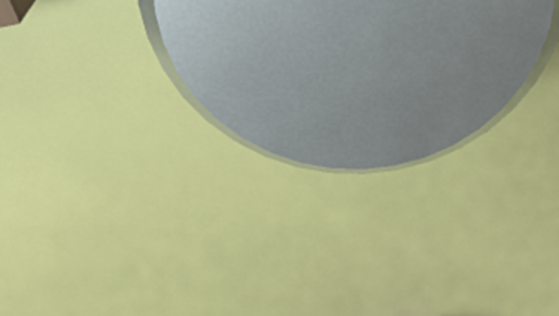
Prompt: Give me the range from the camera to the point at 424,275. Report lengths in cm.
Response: 25.8

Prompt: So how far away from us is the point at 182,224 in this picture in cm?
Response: 25.3

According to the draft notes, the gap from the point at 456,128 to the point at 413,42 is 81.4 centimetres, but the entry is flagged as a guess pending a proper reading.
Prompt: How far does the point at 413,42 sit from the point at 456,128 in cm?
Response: 2.2

